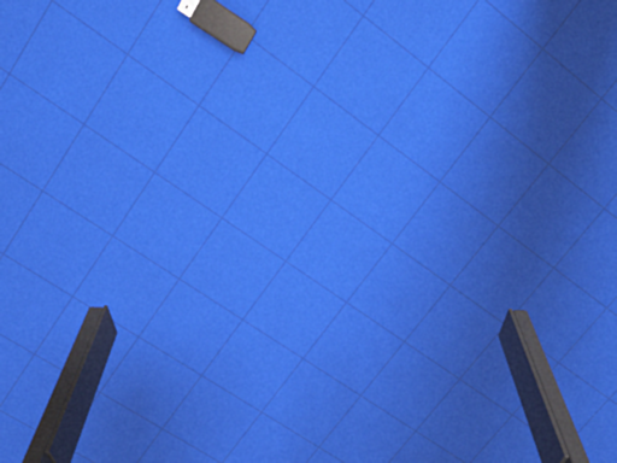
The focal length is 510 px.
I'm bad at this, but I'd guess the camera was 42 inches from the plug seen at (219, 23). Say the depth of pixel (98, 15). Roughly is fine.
I'd estimate 12 inches.
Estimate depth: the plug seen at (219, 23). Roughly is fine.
Approximately 12 inches.
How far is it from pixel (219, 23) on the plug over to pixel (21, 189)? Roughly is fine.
I'd say 7 inches.
